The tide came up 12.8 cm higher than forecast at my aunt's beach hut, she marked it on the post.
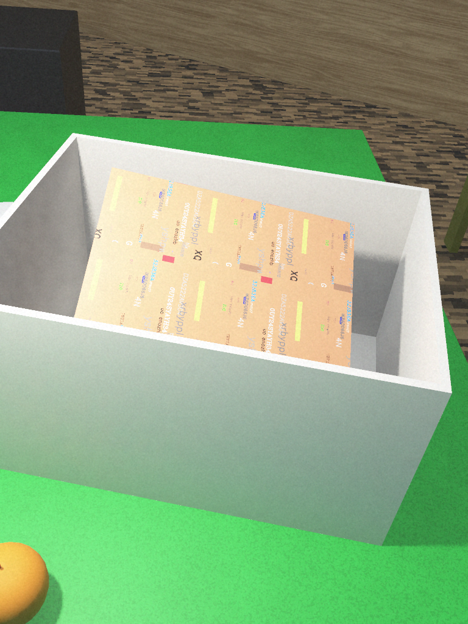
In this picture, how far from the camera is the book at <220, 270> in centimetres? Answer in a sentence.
In camera coordinates, the book at <220, 270> has a depth of 56.7 centimeters.
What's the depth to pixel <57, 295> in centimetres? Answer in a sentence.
The depth of pixel <57, 295> is 73.6 centimeters.
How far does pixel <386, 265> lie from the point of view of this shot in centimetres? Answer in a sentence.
The distance between the lens and pixel <386, 265> is 74.7 centimeters.
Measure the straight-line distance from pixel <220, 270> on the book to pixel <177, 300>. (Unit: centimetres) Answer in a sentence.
The segment joining pixel <220, 270> on the book and pixel <177, 300> has a length of 5 centimeters.
